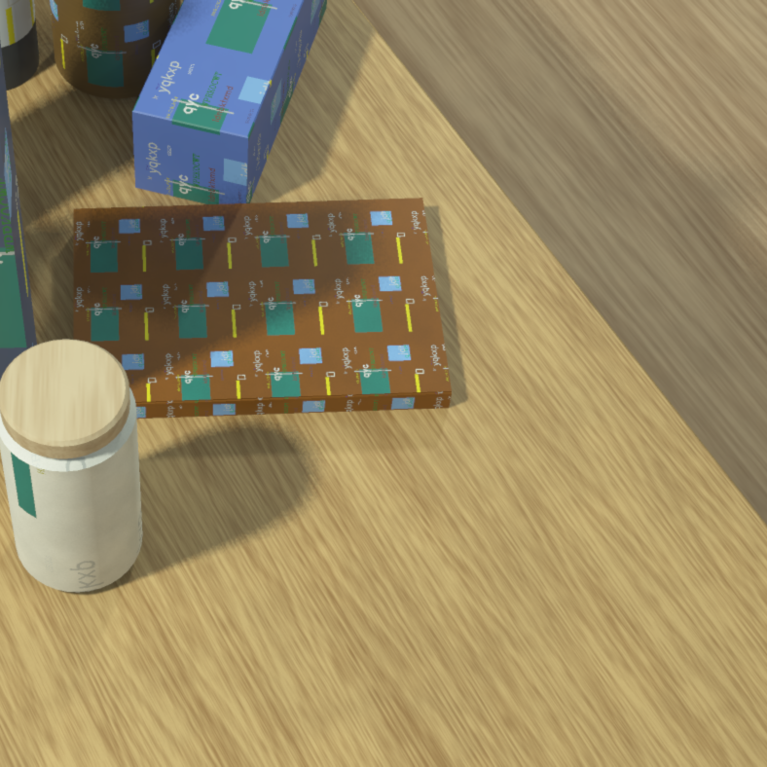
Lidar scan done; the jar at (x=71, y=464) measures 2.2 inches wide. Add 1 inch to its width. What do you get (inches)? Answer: 3.2
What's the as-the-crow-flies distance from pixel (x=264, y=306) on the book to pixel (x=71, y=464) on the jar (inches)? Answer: 7.9
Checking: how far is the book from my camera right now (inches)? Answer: 35.6
